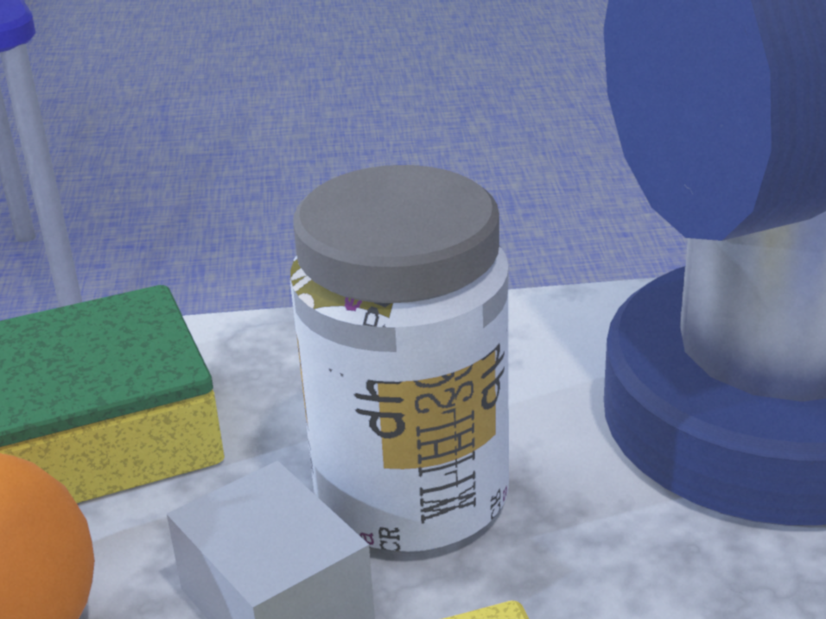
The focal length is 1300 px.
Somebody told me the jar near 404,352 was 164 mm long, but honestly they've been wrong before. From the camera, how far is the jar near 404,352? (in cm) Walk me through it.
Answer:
True span ≈ 12.0 cm
Opposite edges: (397, 165), (403, 551)
Apparent span = √((403 − 397)² + (551 − 165)²) = 386 px
Depth = focal length × true span ÷ apparent span = 1300 × 12.0 ÷ 386 = 40.4 cm
